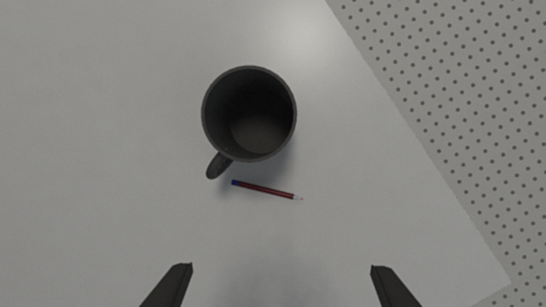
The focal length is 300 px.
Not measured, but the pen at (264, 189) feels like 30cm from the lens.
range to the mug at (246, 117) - 36cm
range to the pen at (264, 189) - 36cm
